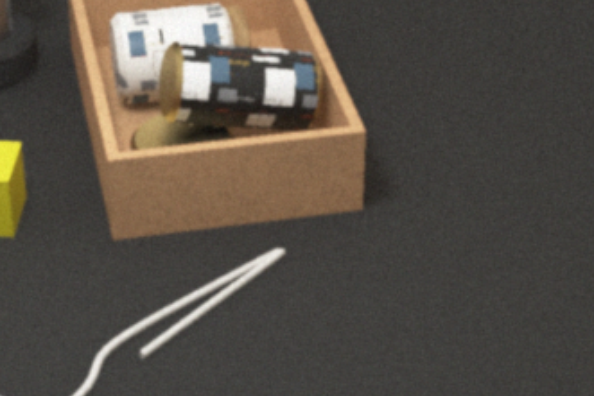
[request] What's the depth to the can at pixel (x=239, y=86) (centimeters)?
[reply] 133 cm.
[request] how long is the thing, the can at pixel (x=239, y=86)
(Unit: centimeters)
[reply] 13 cm.
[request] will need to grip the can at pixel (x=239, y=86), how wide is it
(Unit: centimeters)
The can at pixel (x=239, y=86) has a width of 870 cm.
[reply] That 870 cm doesn't fit this picture. I'd estimate 6 cm.
